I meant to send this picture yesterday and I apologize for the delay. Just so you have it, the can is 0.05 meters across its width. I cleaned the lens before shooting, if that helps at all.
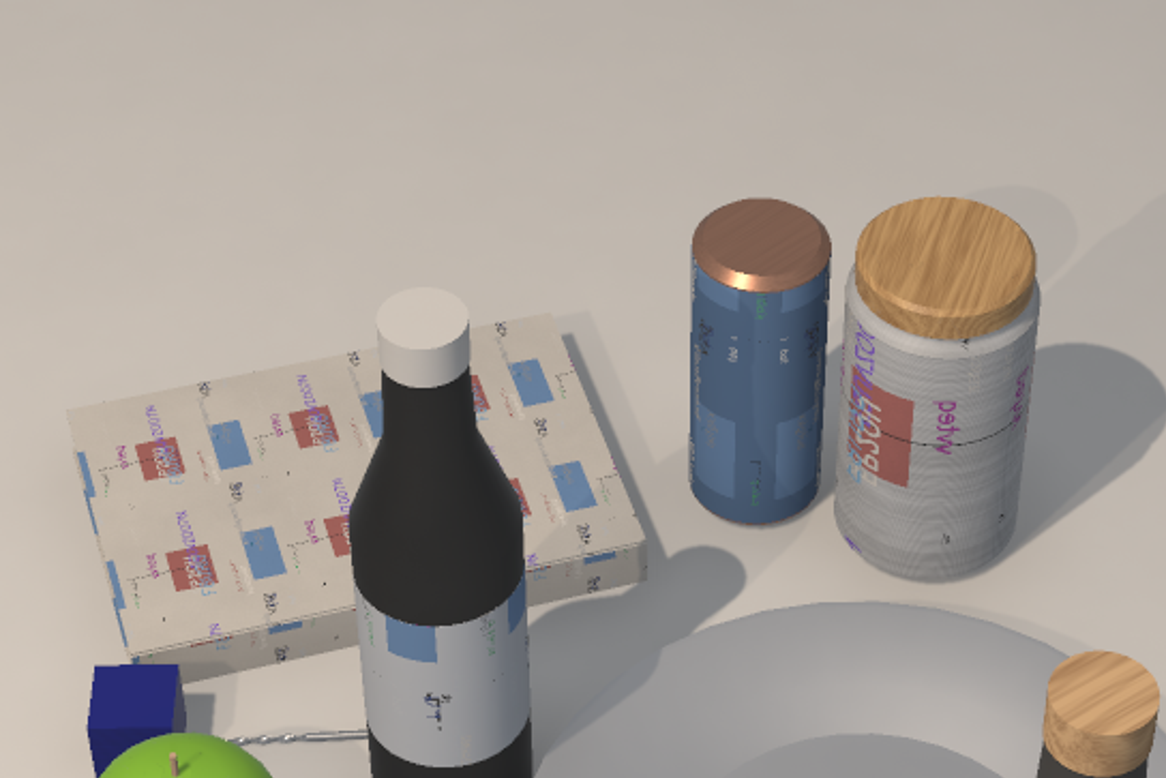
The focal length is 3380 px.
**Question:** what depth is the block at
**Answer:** 1.21 meters

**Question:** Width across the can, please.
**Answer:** 0.05 meters

